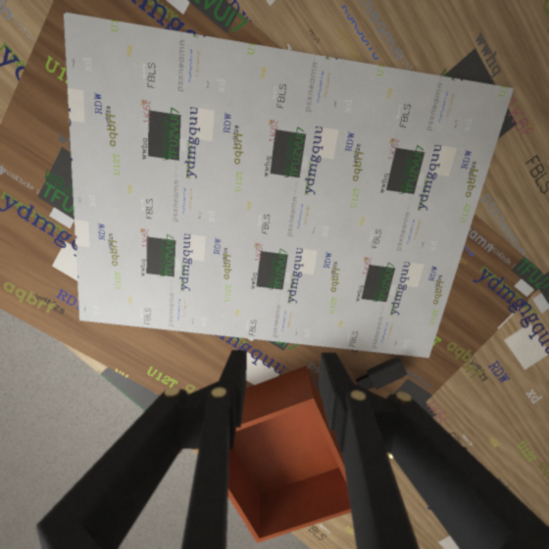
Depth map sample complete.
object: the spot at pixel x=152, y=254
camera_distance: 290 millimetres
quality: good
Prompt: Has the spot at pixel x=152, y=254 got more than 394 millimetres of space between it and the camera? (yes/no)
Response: no

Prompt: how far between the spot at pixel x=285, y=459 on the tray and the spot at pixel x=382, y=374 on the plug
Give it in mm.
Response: 163

